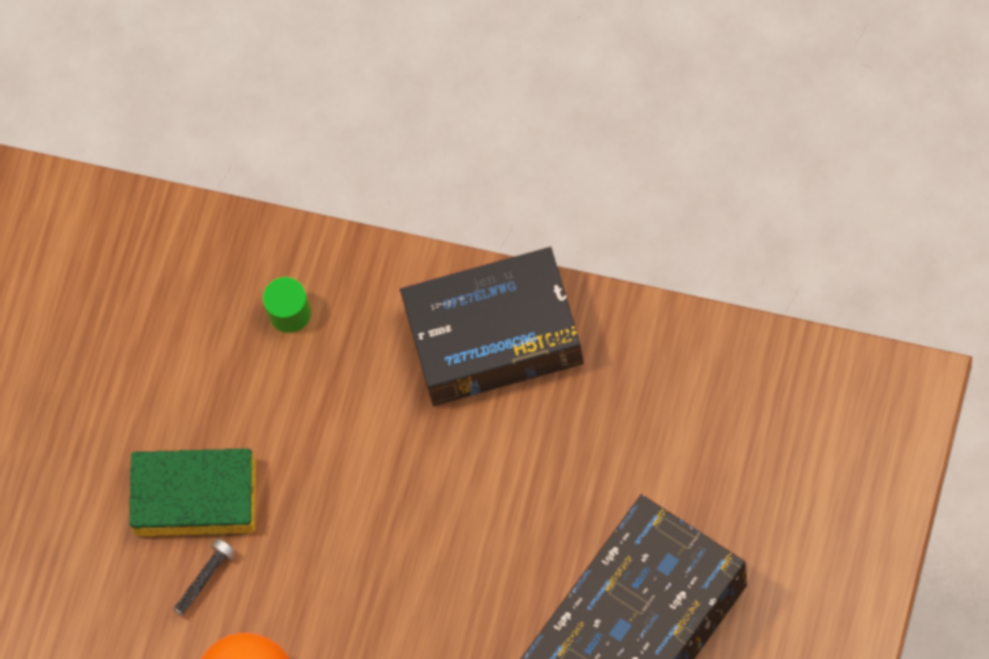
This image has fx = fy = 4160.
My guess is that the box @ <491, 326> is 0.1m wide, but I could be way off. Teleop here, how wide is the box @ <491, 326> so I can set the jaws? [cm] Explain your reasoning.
Depth: about 311.6 cm
Edges: (415, 347), (568, 304)
Size in the image = sqrt((568 - 415)^2 + (347 - 304)^2) = 159 px
True size = depth * size in the image / focal length = 311.6 * 159 / 4160 = 11.9 cm
